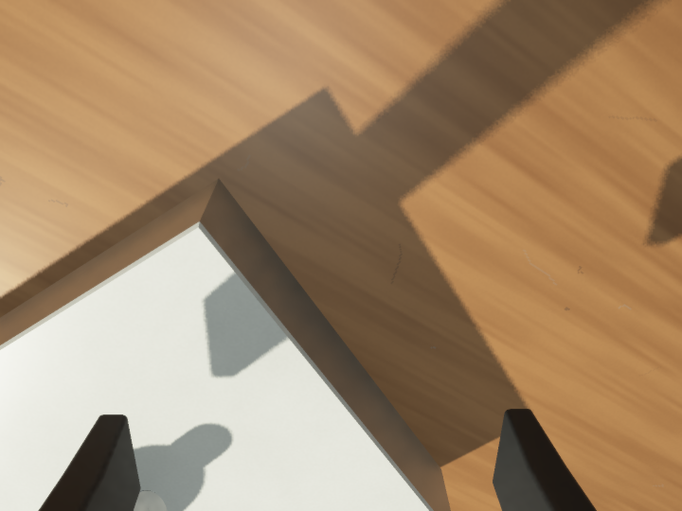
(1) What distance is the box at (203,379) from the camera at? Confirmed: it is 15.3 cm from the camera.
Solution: The z-distance from the camera to the box at (203,379) is 15.3 cm.
